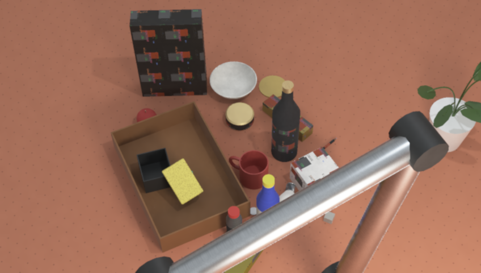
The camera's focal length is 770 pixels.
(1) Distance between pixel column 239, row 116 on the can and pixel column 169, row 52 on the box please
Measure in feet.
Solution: 0.9 feet
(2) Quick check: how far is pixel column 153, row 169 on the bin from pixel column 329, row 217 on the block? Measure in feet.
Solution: 1.7 feet
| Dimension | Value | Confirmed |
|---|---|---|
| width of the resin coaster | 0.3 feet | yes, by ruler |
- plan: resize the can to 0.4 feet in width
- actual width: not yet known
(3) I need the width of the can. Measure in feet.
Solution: 0.3 feet
